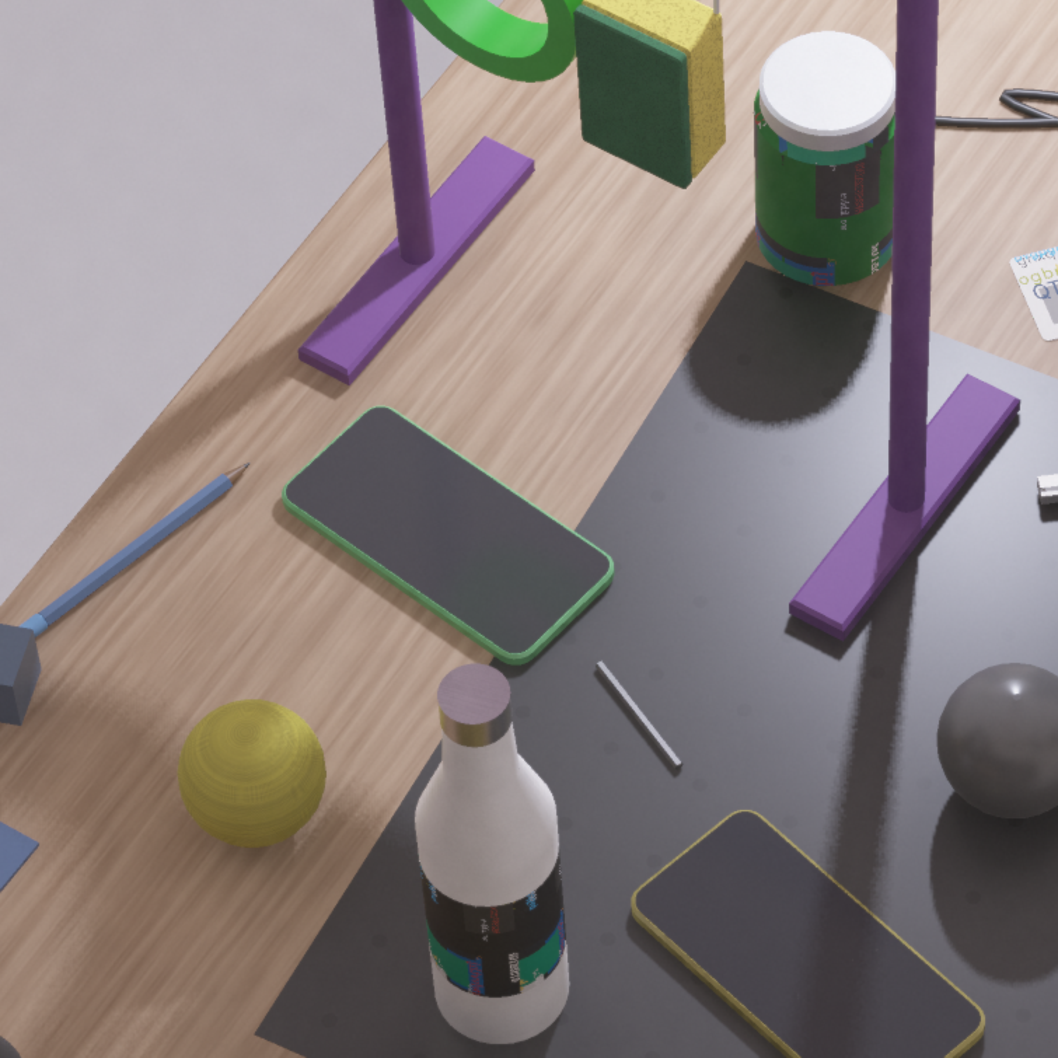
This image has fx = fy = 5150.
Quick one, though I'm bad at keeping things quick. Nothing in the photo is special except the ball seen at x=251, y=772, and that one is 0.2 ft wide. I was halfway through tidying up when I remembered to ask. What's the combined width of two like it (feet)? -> 0.4 ft.
